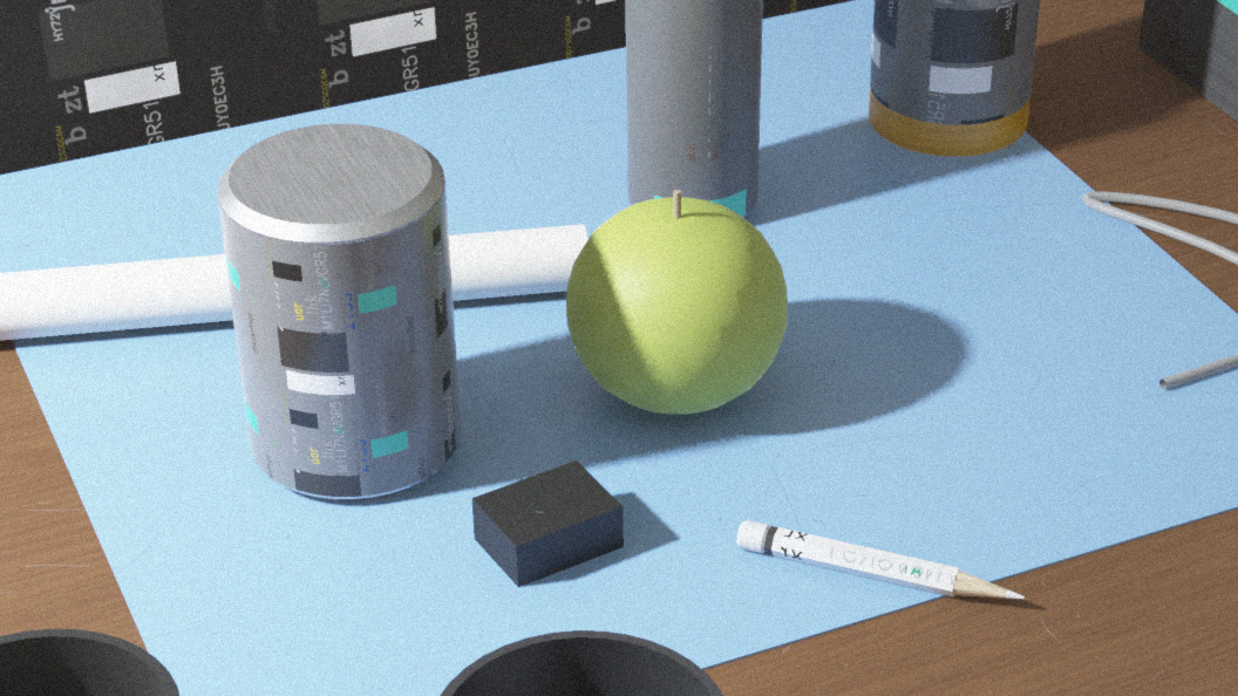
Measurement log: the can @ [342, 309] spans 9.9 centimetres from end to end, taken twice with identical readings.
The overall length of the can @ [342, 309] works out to 9.9 centimetres.
